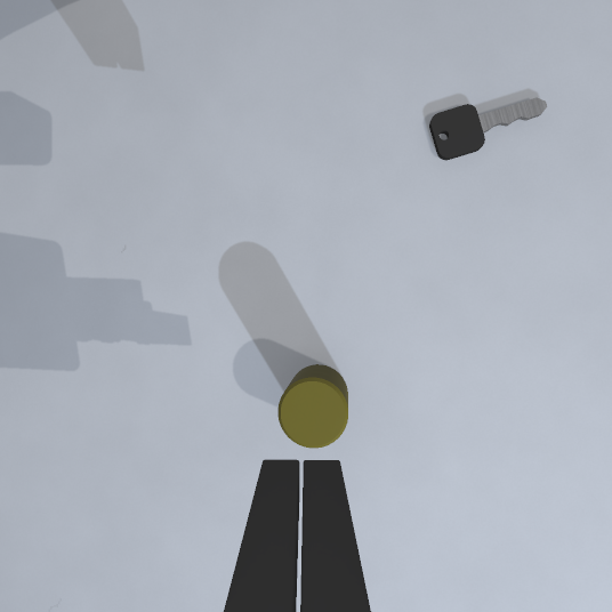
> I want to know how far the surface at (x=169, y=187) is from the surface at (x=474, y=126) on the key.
About 5.4 inches.
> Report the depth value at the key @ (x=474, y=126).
About 7 inches.
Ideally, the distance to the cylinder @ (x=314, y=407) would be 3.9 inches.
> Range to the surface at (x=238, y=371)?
About 7.6 inches.
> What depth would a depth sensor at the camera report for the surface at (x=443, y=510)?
About 7.3 inches.
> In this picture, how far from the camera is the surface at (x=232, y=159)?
About 7.5 inches.
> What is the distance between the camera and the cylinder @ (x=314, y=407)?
About 6.1 inches.
